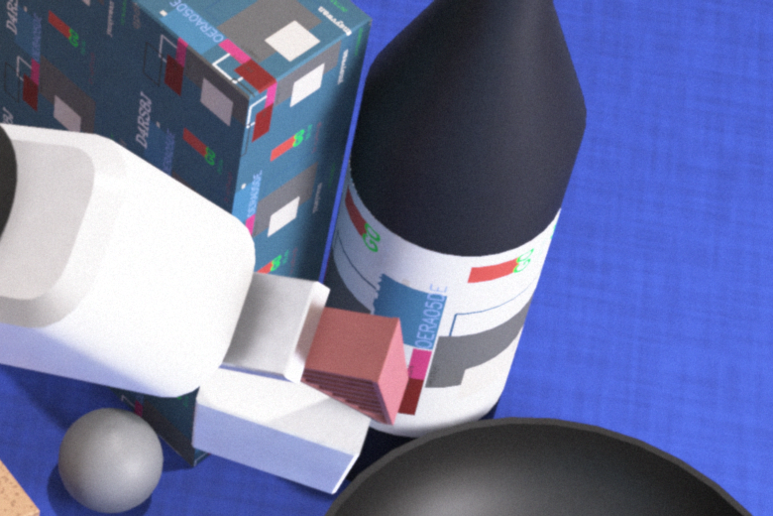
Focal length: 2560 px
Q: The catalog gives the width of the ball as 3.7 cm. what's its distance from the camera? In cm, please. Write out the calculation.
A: Physical size = 3.7 cm (given)
Edges: (63, 483), (157, 436)
Size in pixels = sqrt((157 - 63)^2 + (483 - 436)^2) = 105 px
Distance from the camera = focal length * physical size / size in pixels = 2560 * 3.7 / 105 = 90.2 cm
